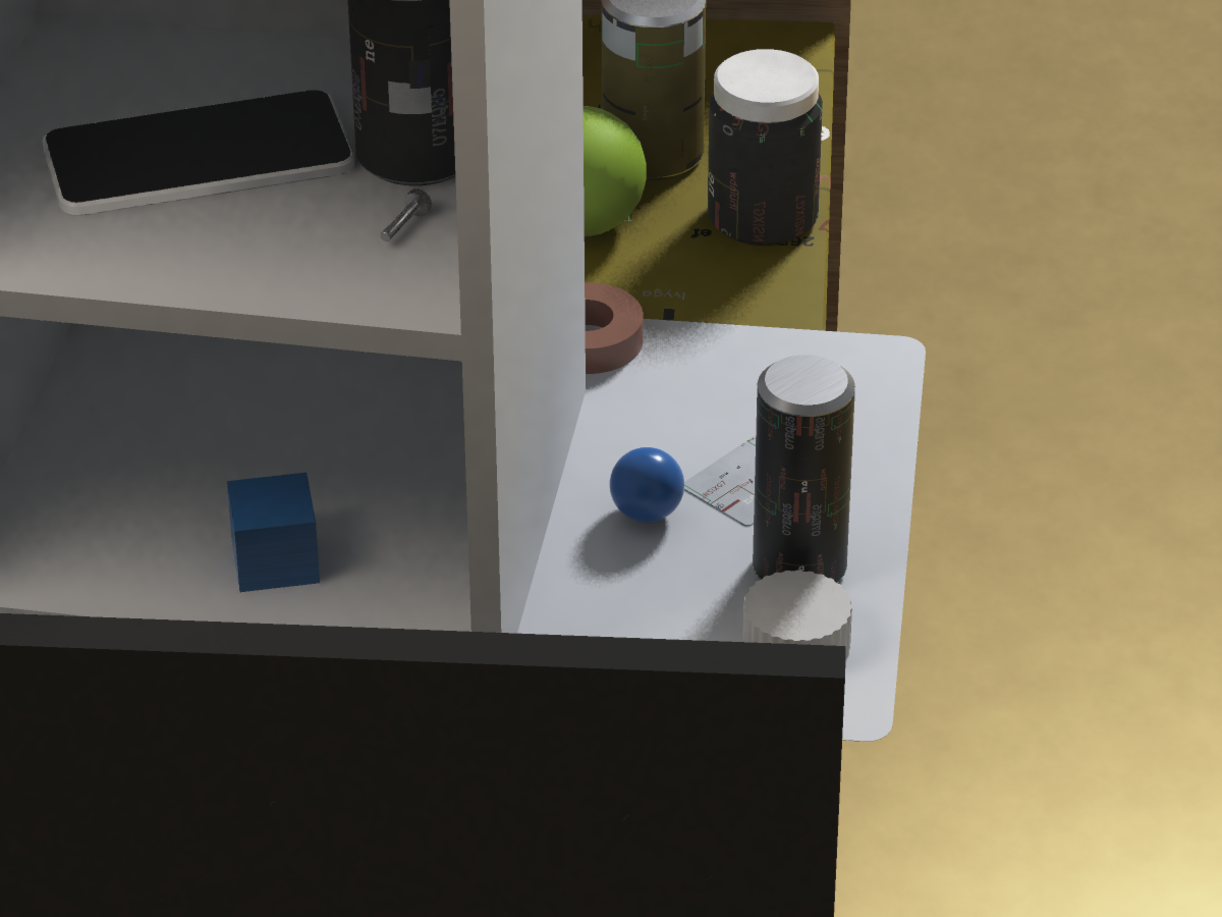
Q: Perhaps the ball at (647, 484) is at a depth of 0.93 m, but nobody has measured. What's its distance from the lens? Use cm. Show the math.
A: Real size ≈ 4.2 cm
Edge pixels: (610, 484), (683, 484)
Apparent size = 683 - 610 = 73 px
Focal length ≈ 3800 px
Distance = focal length × real size / apparent size = 3800 × 4.2 / 73 = 218.6 cm
